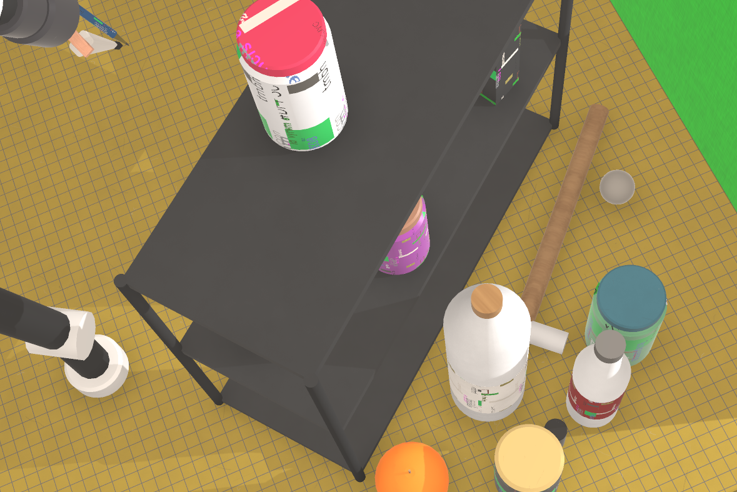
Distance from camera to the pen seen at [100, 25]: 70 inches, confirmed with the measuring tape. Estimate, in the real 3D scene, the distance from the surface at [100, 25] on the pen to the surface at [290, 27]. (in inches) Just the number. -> 23.4
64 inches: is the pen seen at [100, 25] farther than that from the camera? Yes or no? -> Yes
